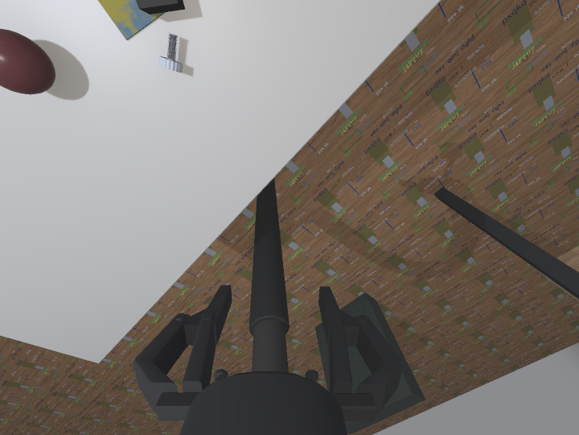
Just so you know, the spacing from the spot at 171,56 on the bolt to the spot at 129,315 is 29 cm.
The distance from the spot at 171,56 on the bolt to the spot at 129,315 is 29 cm.
